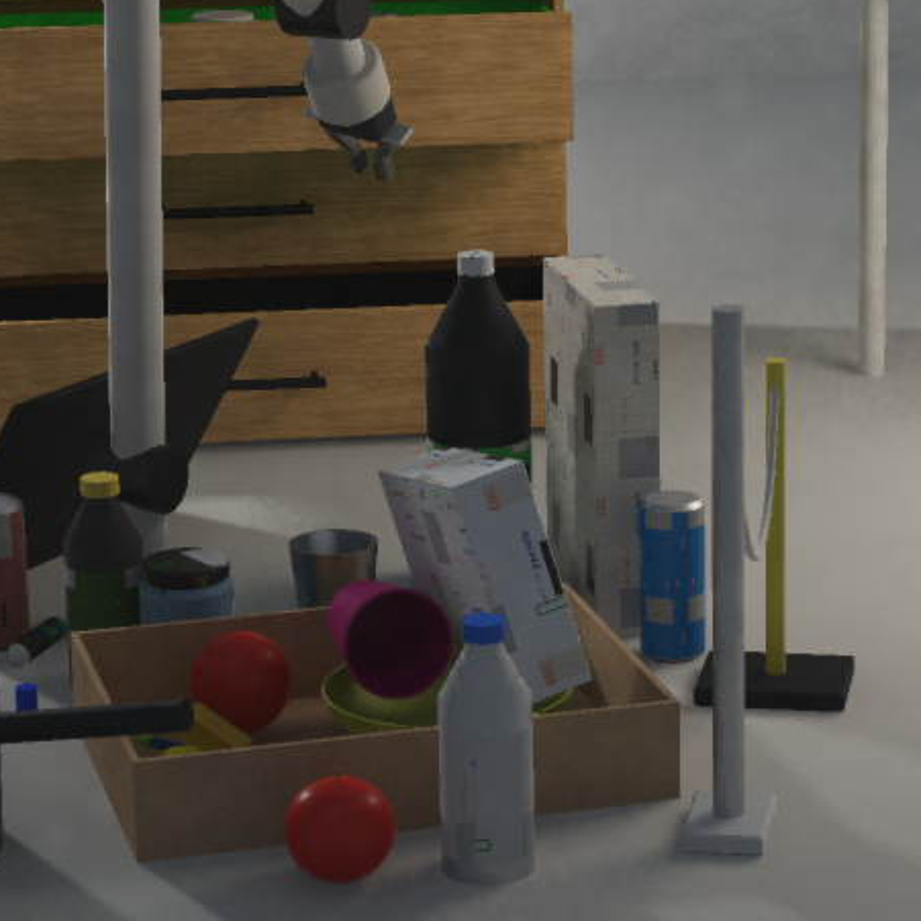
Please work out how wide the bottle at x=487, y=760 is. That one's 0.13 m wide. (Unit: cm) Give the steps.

True span = 13.0 cm (your figure)
Answer: 13.0 cm
